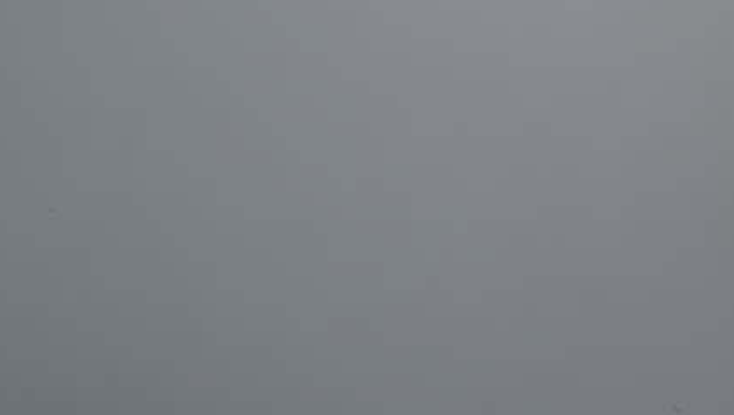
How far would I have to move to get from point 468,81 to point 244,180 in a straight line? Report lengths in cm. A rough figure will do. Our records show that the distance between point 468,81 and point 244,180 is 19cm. 19cm.
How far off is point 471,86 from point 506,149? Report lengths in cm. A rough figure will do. 5cm.
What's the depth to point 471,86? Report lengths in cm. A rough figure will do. 62cm.
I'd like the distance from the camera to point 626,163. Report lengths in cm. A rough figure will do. 58cm.
